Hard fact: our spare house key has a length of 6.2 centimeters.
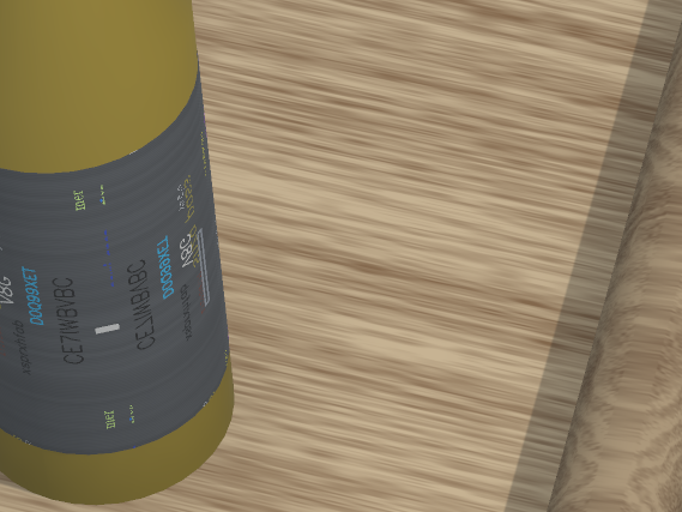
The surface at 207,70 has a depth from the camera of 99 centimeters.
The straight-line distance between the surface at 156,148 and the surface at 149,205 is 1.3 centimeters.
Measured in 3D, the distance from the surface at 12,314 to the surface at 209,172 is 4.4 centimeters.
